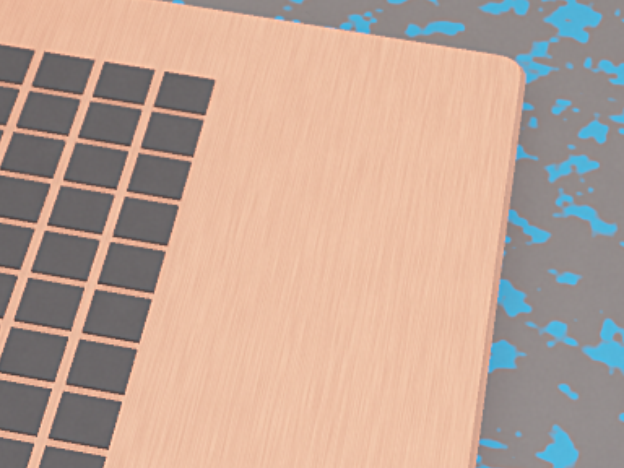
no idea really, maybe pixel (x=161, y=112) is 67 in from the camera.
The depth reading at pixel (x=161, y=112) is 25 in.
